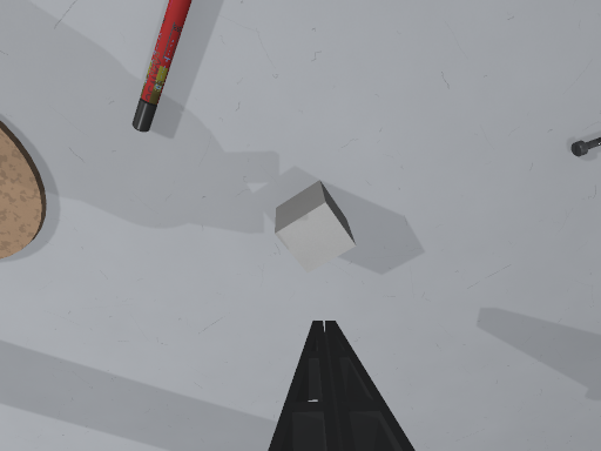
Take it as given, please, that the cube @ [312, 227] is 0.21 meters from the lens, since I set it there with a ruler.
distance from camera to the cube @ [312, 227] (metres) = 0.21
